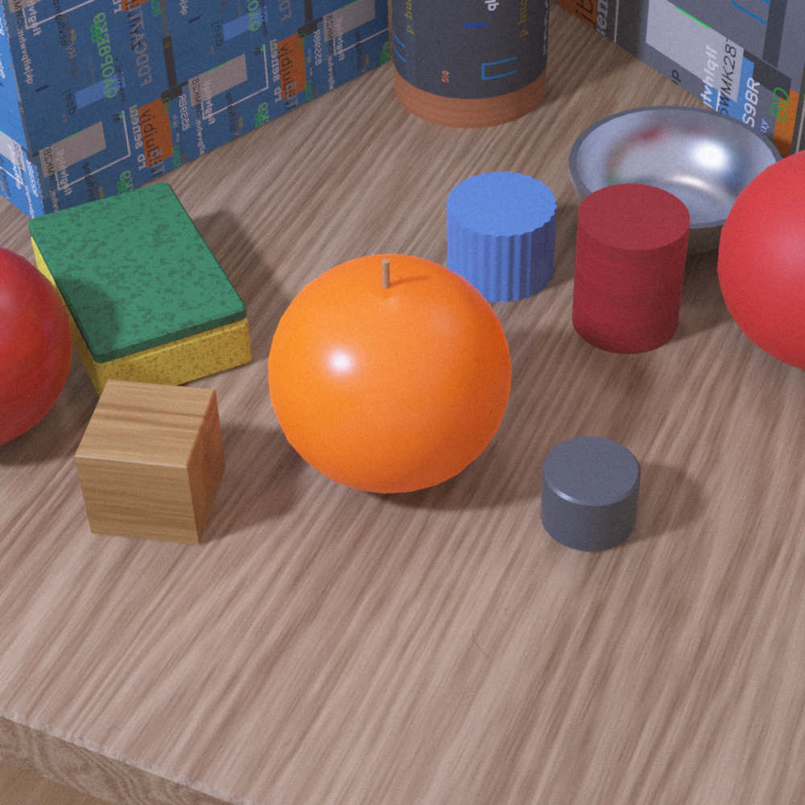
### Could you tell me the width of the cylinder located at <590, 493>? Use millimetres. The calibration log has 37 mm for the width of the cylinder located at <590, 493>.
37 mm

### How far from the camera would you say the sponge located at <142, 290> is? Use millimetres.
732 mm

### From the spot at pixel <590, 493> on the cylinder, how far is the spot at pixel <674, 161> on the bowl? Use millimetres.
255 mm

